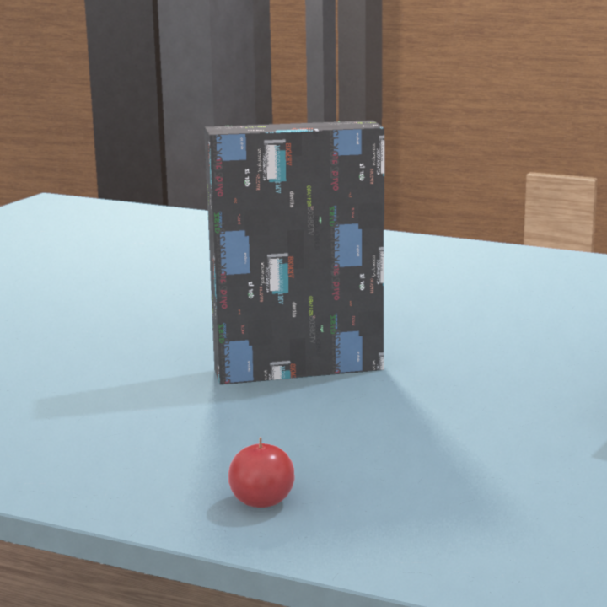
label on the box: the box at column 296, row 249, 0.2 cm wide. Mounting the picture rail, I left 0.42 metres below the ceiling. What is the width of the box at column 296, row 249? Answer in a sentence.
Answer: Roughly 0.2 metres. The 0.2 cm figure must have the wrong number or unit.
